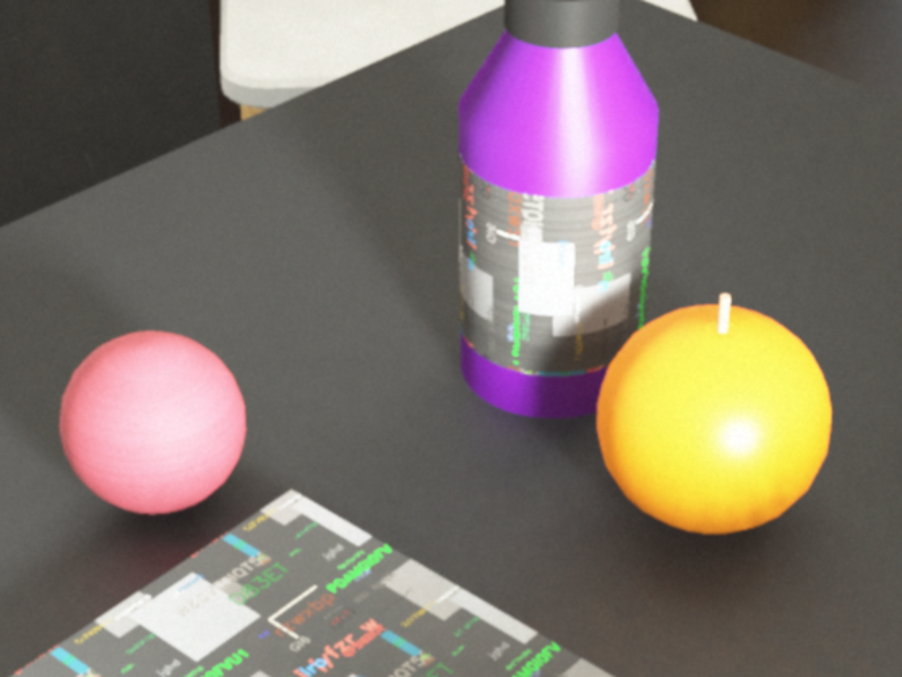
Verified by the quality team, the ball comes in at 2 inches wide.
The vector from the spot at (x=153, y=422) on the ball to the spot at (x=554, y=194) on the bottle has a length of 5 inches.
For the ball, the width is 2 inches.
